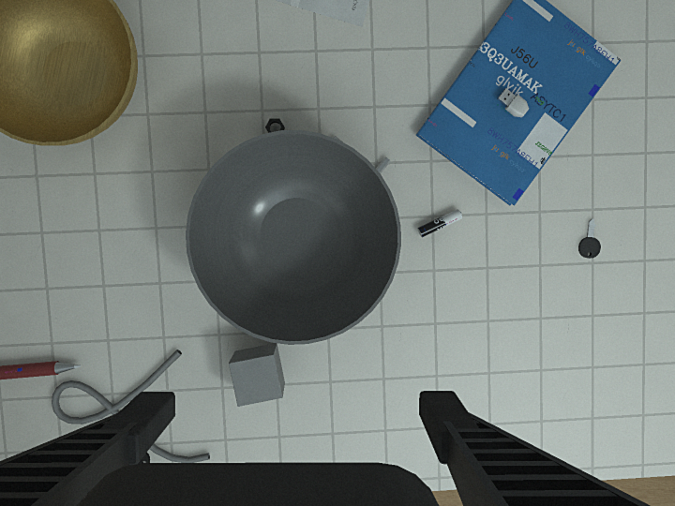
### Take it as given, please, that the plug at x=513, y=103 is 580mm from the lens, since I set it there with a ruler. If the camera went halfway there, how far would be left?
290mm.

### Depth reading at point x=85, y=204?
Roughly 593mm.

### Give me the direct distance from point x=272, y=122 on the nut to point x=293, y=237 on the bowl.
Roughly 133mm.

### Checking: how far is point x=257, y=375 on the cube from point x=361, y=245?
Roughly 183mm.

